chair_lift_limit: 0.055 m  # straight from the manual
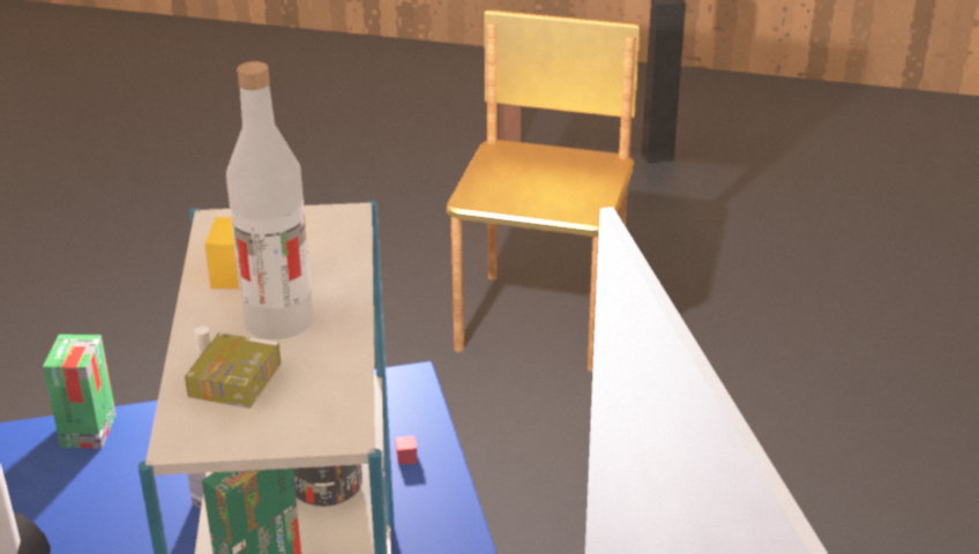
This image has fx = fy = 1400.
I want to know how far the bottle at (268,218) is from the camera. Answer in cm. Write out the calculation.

True size ≈ 7.4 cm
Edge pixels: (230, 203), (302, 197)
Apparent size = √((302 - 230)² + (203 - 197)²) = 72 px
Depth = focal length · true size / apparent size = 1400 · 7.4 / 72 = 143.9 cm
